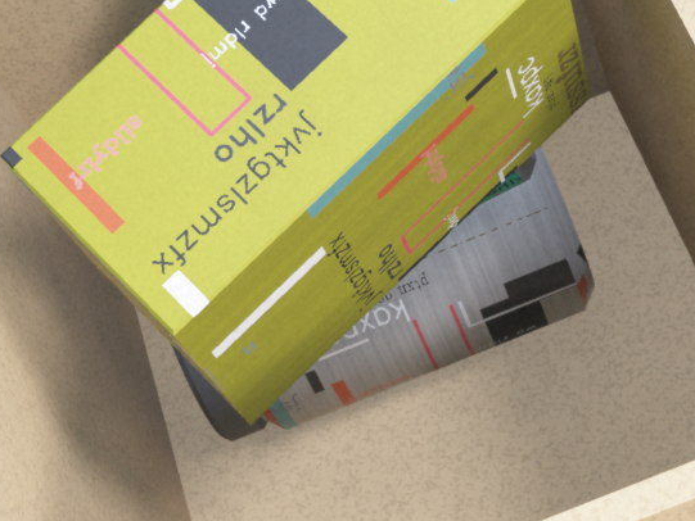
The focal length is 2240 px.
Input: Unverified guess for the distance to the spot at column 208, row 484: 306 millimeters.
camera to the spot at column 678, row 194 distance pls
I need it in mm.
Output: 690 millimeters
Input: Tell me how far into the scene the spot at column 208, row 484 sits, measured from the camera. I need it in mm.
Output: 742 millimeters
